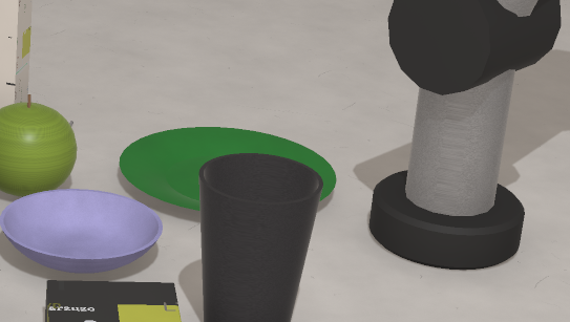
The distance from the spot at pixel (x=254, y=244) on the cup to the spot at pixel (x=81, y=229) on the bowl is 22cm.
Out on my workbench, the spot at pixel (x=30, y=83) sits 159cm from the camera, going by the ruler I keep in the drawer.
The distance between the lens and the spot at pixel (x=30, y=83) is 159cm.
